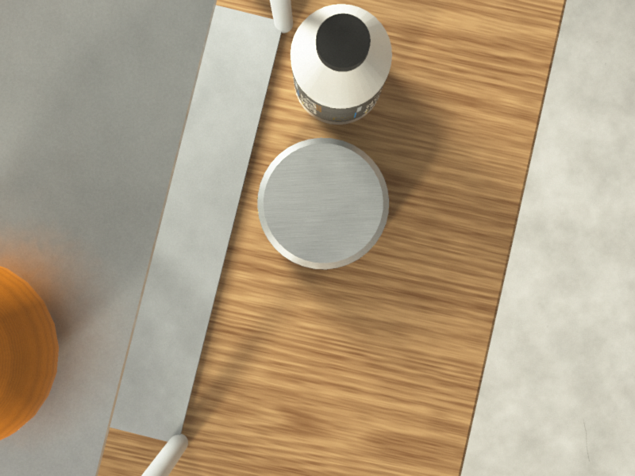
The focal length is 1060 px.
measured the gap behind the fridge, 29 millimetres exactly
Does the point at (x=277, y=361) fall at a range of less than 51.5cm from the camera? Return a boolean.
False
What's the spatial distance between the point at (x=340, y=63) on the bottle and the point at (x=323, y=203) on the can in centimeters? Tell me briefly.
Roughly 12.6cm.
